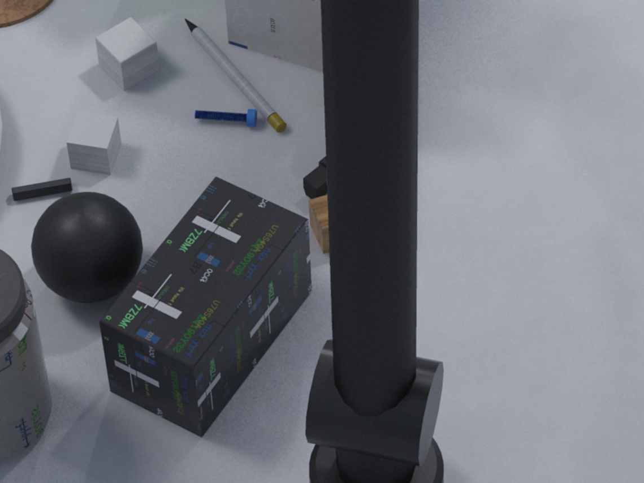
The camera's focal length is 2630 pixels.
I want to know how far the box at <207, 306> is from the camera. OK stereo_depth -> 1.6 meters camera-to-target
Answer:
1.6 meters
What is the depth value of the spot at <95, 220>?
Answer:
1.7 meters
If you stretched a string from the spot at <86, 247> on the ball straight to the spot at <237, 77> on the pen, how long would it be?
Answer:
0.2 meters
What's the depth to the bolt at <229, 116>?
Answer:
1.8 meters
